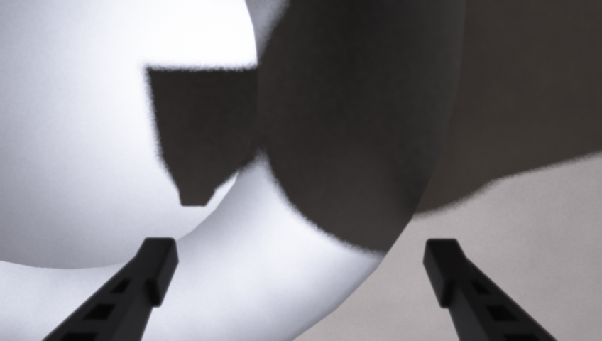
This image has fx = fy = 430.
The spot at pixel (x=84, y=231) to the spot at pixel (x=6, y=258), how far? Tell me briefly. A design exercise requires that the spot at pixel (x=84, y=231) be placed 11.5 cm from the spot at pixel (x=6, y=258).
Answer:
About 3 cm.
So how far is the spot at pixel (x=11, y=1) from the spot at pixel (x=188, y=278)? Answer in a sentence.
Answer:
My estimate is 9 cm.
